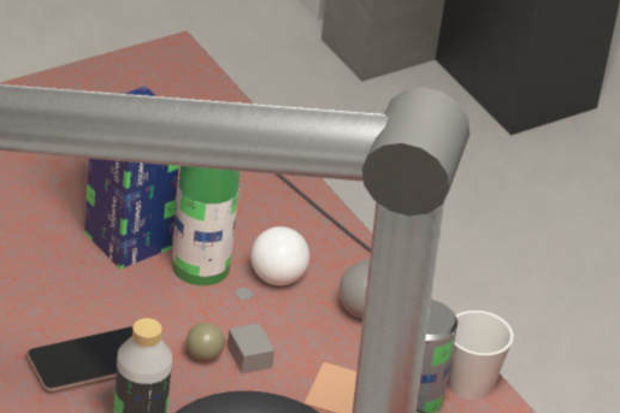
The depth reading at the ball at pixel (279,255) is 10.2 feet.
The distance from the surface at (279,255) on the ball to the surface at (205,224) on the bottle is 0.3 feet.
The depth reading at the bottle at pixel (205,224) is 10.1 feet.
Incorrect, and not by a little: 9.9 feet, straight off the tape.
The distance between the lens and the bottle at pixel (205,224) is 9.9 feet.
